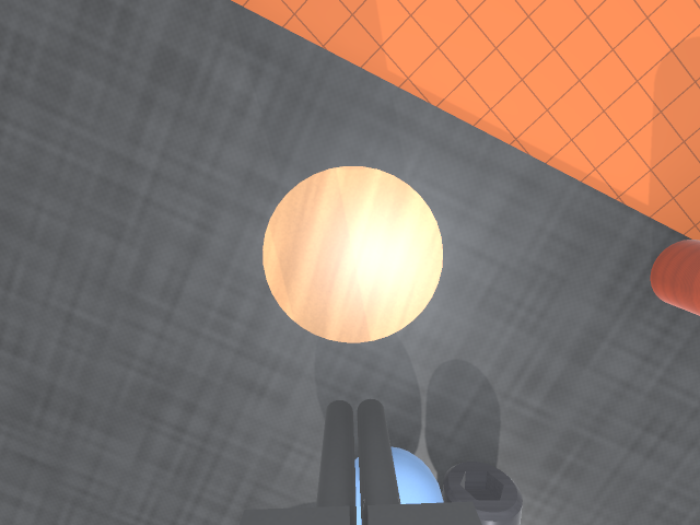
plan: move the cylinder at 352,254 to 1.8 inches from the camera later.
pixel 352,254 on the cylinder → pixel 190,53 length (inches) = 4.1
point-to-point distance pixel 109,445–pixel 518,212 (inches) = 8.1
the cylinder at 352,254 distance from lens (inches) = 4
